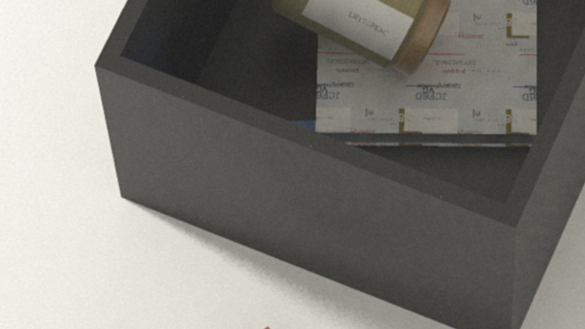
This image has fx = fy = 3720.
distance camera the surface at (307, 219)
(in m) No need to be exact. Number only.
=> 2.5
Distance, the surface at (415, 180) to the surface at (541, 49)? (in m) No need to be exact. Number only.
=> 0.3
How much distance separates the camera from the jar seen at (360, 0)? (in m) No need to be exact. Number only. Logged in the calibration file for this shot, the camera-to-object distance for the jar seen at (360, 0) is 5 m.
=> 5
